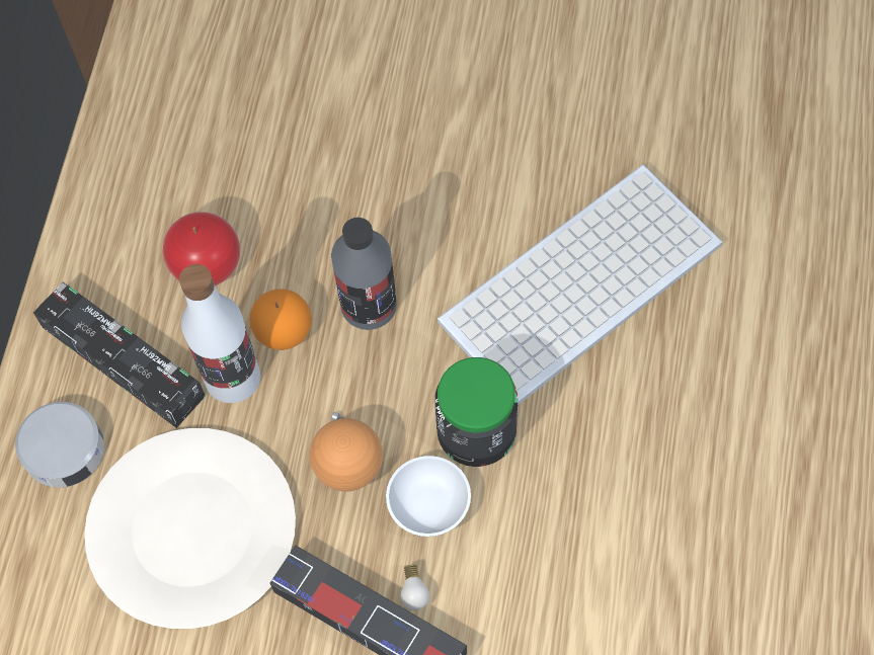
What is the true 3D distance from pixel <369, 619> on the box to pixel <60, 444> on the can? Measured point to point, pixel <369, 619> on the box and pixel <60, 444> on the can are 0.37 meters apart.
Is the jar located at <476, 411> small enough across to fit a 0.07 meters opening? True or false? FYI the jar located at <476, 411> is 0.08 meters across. False.
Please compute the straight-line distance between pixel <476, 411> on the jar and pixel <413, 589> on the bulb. In the real scene, pixel <476, 411> on the jar and pixel <413, 589> on the bulb are separated by 0.19 meters, point to point.
